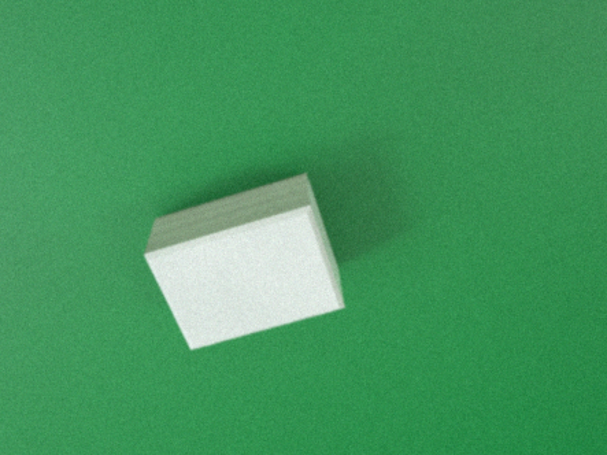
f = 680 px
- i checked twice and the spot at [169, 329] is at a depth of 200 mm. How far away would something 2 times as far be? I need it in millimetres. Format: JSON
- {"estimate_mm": 400}
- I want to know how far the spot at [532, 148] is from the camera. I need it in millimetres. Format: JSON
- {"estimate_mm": 178}
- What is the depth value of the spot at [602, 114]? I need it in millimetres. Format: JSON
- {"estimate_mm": 174}
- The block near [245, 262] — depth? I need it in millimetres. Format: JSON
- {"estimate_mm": 166}
